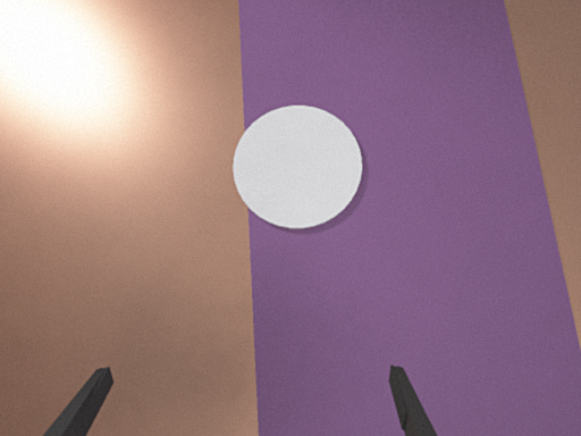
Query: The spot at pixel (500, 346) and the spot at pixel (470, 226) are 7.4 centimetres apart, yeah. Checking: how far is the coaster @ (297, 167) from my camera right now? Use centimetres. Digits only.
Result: 25.8
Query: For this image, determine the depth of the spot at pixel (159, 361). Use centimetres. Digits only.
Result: 24.1
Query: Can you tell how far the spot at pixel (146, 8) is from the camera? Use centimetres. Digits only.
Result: 29.8
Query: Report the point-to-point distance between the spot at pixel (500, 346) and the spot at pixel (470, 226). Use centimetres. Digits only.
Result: 7.4
